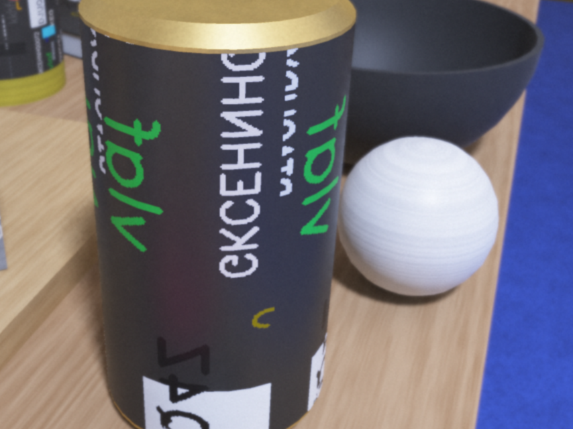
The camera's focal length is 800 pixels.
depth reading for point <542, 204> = 73.9 inches
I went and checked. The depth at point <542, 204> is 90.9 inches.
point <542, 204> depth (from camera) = 90.9 inches
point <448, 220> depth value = 12.6 inches
